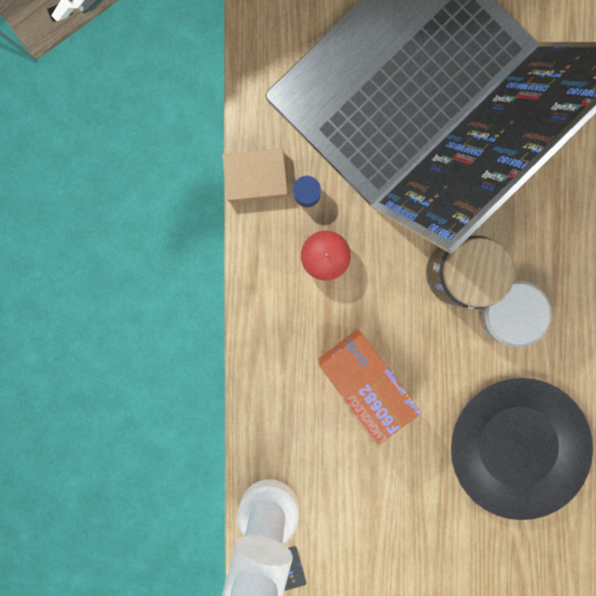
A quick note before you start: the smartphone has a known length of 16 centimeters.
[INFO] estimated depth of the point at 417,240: 78 centimeters
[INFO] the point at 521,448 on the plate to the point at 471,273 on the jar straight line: 27 centimeters
